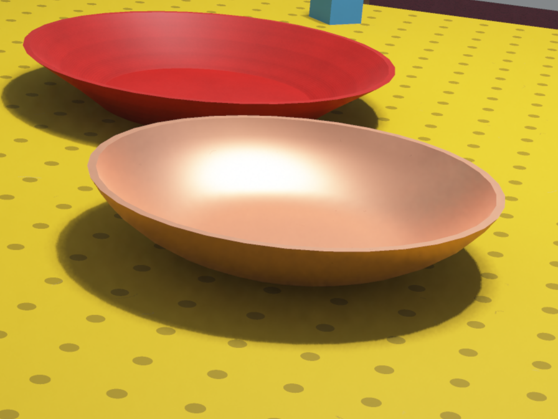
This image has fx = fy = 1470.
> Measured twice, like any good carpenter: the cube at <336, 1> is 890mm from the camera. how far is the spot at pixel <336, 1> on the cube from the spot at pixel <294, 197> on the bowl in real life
343mm
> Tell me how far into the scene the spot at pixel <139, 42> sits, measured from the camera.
752mm
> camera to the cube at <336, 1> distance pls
890mm
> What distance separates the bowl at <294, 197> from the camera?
570mm
